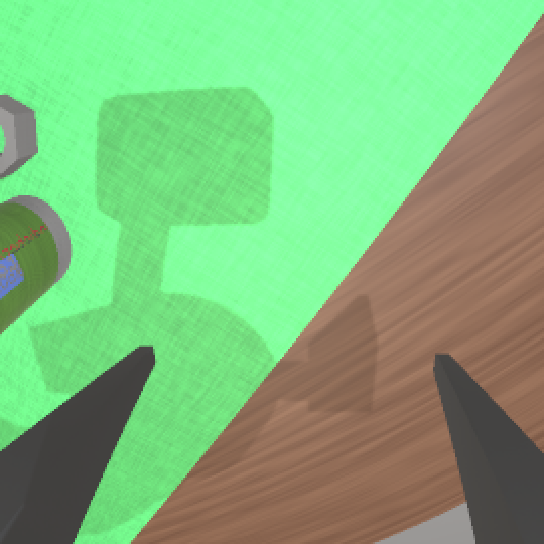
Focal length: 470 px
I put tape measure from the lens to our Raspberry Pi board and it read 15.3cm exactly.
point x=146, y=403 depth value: 28.2cm
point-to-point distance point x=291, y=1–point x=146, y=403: 24.2cm
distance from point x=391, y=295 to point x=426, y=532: 164.9cm
